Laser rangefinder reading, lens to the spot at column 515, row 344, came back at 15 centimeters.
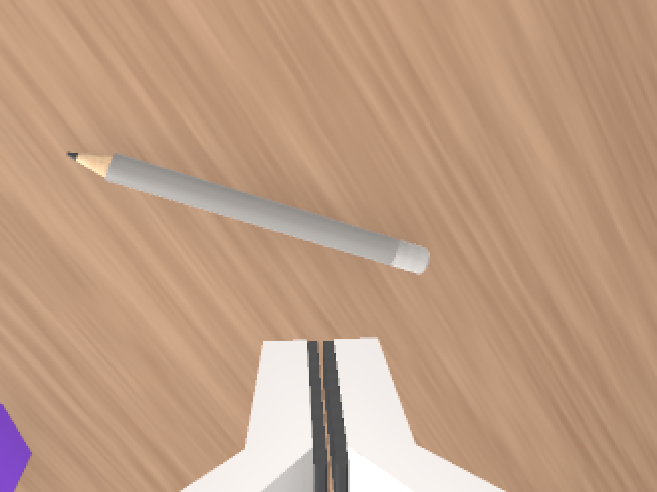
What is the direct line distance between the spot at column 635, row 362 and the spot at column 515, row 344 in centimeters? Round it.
It comes to 3 centimeters.
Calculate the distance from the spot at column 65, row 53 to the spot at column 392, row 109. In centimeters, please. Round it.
7 centimeters
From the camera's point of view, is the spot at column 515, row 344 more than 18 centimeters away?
No
